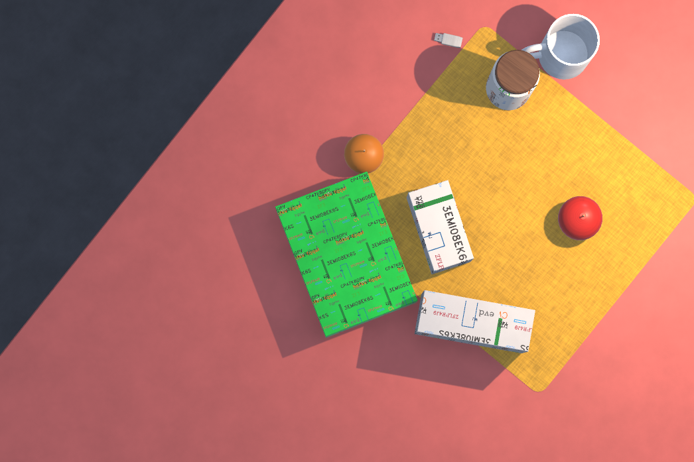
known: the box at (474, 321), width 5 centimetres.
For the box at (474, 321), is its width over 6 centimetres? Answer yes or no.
No

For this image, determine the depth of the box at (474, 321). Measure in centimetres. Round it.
194 centimetres

